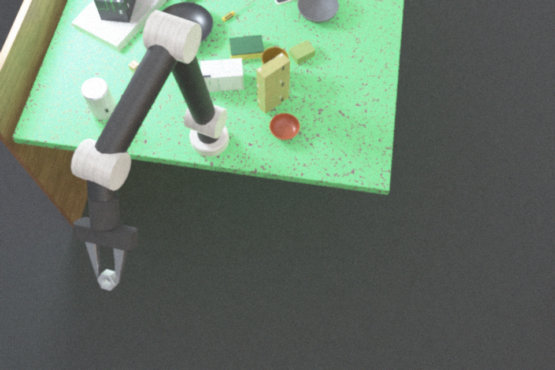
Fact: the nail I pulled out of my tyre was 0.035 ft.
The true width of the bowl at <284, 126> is 0.3 ft.
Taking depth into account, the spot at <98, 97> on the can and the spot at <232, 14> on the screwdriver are 1.7 ft apart.
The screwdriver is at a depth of 6.1 ft.
